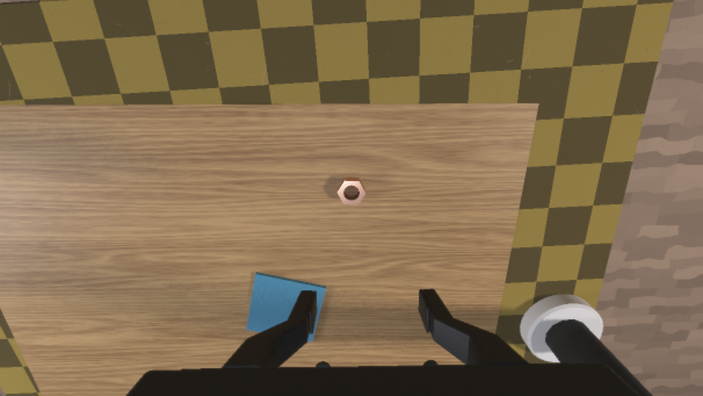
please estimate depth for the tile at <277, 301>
14.7 in
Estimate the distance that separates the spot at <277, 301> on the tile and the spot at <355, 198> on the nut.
6.5 in
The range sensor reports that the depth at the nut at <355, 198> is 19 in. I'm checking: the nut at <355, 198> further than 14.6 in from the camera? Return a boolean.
True
